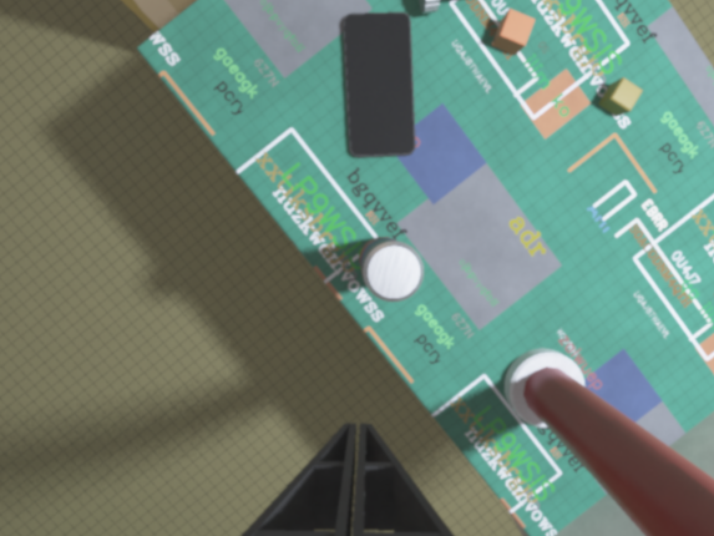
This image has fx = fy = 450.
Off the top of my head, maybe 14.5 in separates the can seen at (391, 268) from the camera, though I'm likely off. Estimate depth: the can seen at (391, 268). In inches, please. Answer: 15.2
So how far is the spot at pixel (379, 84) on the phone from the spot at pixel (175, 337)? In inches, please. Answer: 39
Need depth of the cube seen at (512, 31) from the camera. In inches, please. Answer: 18.5
